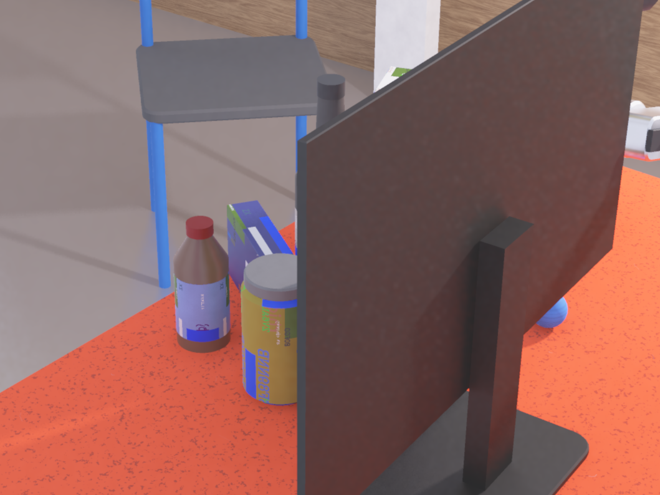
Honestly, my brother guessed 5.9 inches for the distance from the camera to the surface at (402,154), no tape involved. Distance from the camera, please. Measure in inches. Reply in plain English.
Depth: 44.4 inches.
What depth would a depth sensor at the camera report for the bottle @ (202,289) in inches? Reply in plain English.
Somewhere near 62.7 inches.
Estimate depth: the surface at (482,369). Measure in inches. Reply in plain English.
The camera is 53.4 inches from the surface at (482,369).
